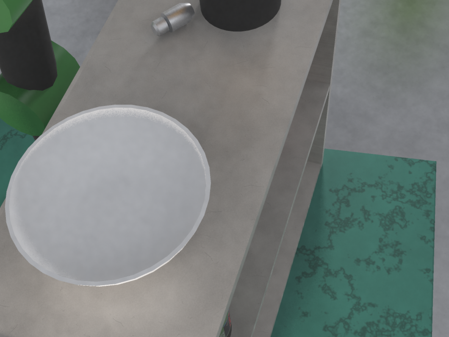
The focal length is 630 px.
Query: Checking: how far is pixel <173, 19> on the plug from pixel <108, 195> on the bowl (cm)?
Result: 18.1 cm
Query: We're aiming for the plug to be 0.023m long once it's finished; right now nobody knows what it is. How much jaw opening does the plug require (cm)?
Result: 1.9 cm
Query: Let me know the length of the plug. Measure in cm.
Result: 4.3 cm
